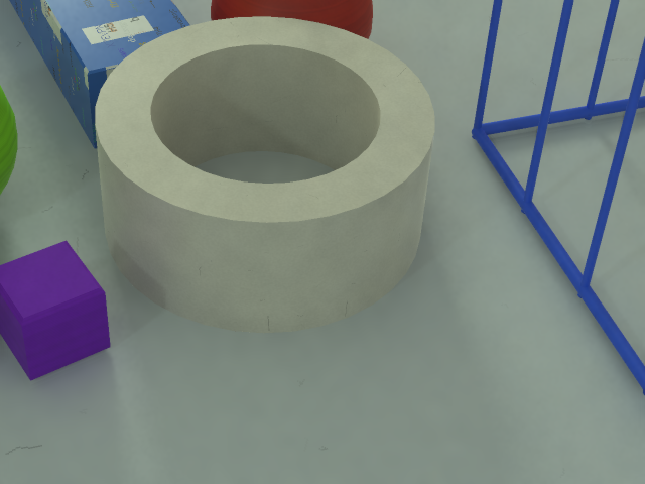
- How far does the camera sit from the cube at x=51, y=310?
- 37.7 centimeters.
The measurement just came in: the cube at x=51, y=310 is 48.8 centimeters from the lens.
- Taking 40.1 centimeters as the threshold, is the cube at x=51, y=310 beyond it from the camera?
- Yes.
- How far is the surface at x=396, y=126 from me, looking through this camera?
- 53.8 centimeters.
